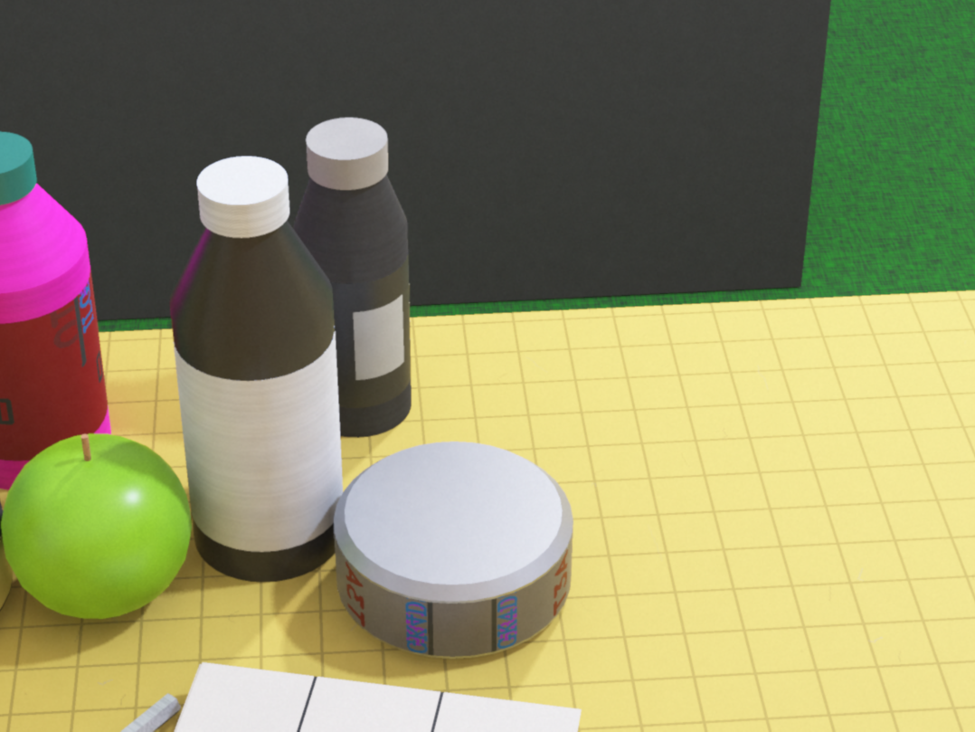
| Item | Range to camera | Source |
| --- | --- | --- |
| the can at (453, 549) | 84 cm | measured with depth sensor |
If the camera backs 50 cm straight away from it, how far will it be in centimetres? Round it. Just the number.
134
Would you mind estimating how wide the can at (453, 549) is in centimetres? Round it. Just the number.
9
